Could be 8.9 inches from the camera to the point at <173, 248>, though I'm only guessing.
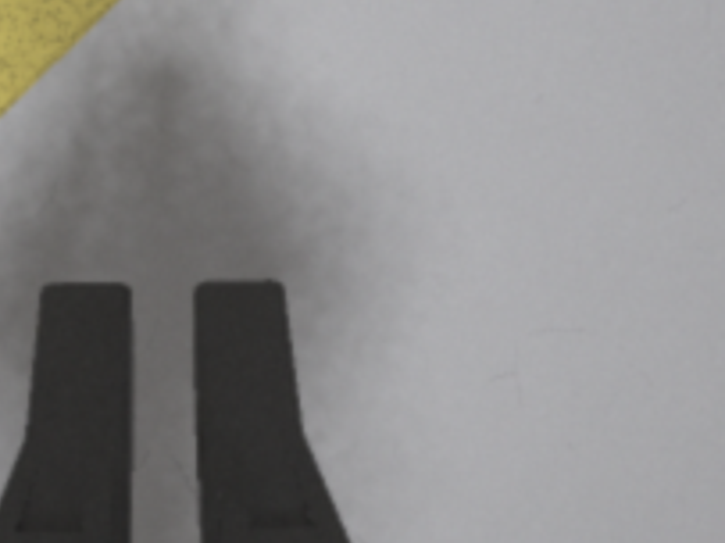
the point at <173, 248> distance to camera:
8.4 inches
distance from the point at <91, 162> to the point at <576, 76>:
4.9 inches
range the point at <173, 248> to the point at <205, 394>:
4.9 inches
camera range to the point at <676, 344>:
12.4 inches
